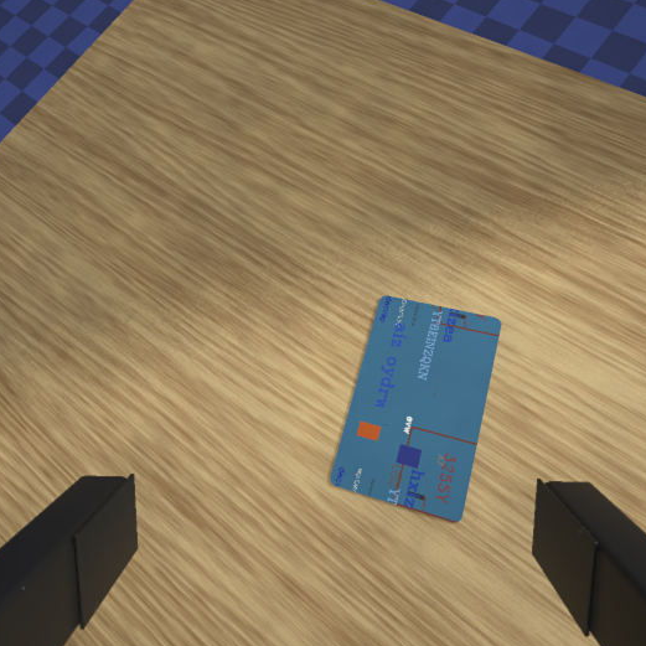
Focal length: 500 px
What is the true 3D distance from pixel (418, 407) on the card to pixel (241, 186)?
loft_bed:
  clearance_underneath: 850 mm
147 mm
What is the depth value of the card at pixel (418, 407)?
207 mm
